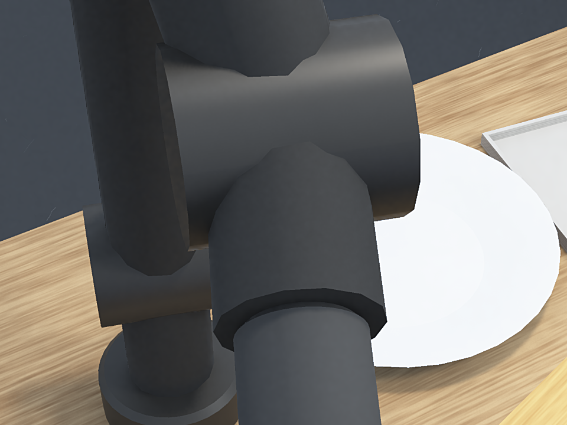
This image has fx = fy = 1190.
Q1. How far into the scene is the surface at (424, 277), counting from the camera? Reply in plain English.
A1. The camera is separated from the surface at (424, 277) by 809 millimeters.

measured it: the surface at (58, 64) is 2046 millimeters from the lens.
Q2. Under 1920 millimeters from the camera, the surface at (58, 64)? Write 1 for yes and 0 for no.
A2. 0

